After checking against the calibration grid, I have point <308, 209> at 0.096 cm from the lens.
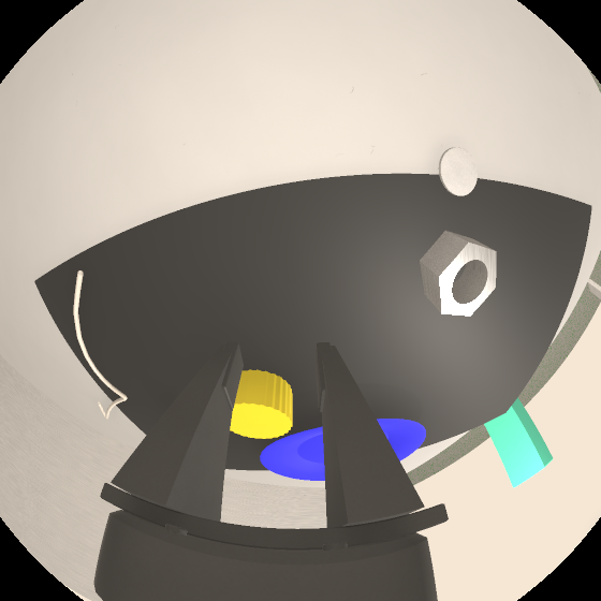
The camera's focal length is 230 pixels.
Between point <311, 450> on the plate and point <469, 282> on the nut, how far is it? Estimated: 0.213 meters.
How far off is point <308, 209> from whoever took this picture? Roughly 0.096 meters. The 0.096 cm figure must have the wrong number or unit.
